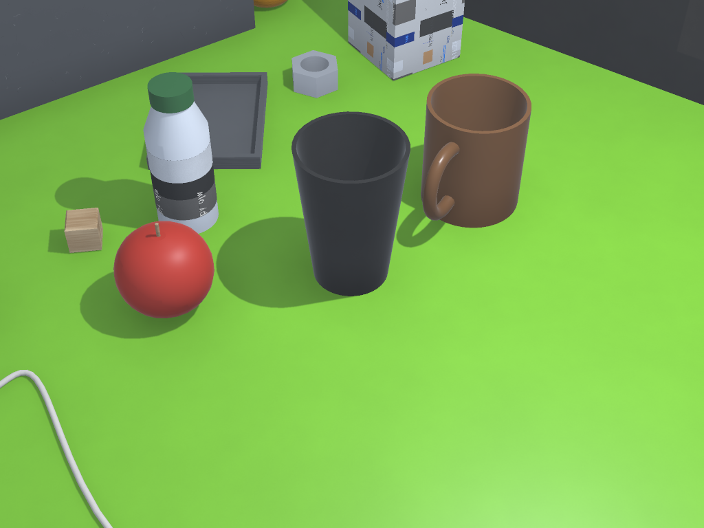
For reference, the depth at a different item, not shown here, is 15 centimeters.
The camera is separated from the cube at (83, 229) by 72.3 centimeters.
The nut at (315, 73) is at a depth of 87 centimeters.
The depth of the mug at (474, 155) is 71.2 centimeters.
